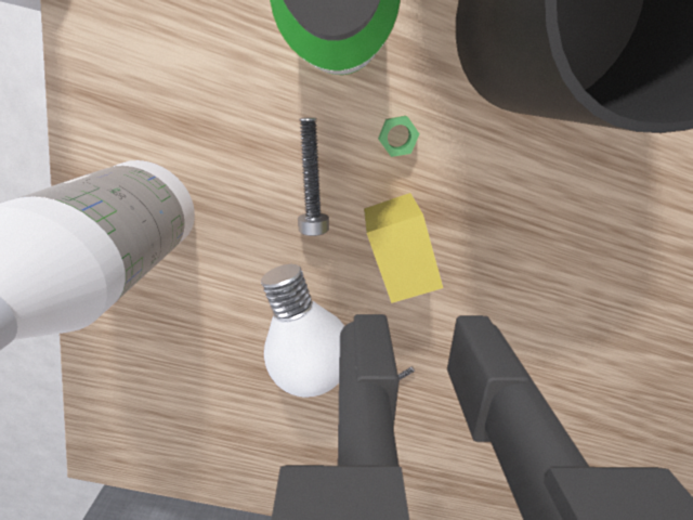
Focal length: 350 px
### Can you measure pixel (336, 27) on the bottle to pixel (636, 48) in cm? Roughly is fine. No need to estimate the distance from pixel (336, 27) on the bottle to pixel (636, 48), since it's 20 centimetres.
20 centimetres

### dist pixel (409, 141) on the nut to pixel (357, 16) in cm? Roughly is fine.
12 centimetres

